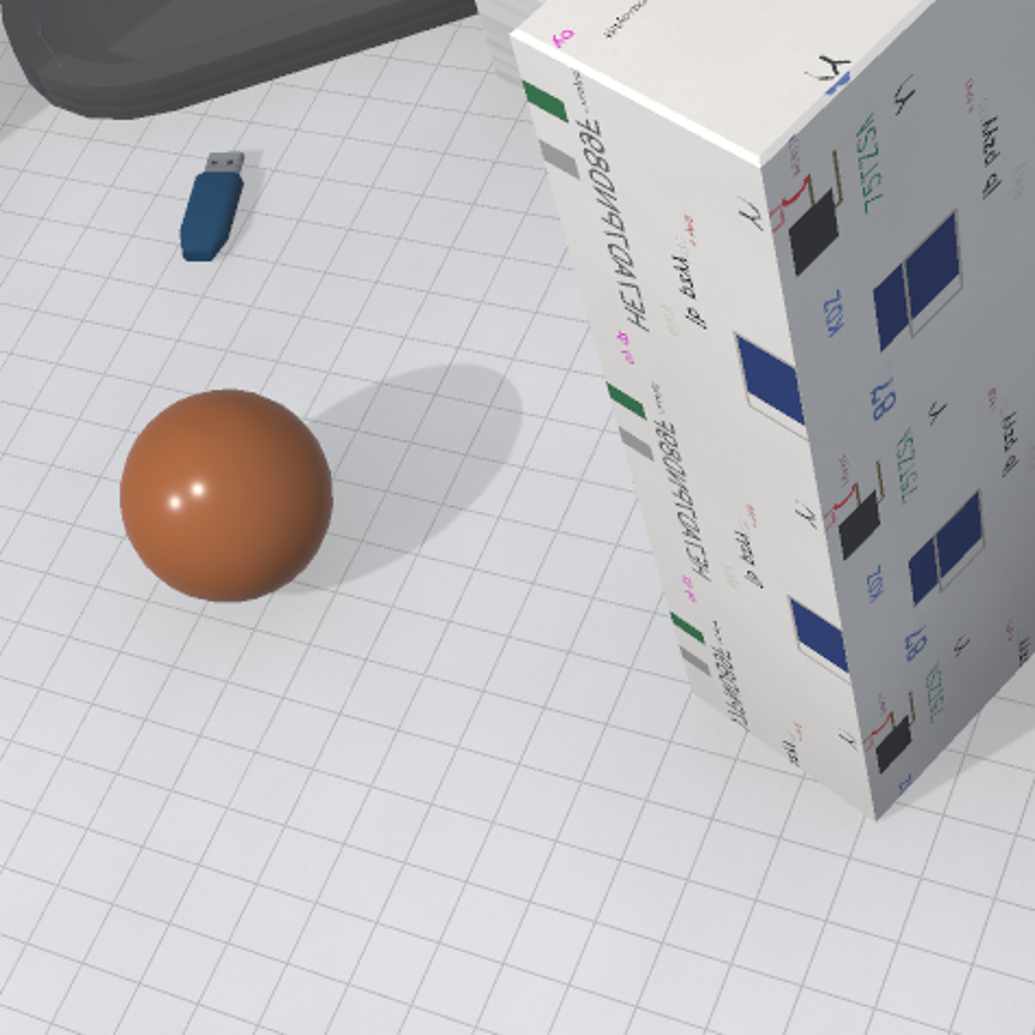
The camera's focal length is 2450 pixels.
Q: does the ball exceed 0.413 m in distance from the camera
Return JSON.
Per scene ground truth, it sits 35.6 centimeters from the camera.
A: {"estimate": false}
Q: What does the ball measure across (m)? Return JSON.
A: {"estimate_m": 0.031}
